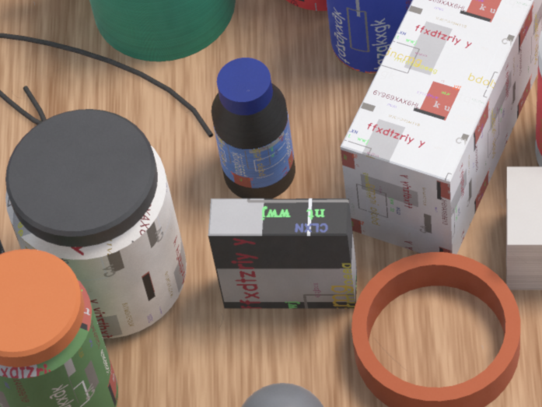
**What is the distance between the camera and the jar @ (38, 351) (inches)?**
41.1 inches

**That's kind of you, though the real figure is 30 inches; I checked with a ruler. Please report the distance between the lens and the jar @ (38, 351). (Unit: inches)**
30 inches

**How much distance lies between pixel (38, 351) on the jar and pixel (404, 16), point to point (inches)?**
8.3 inches

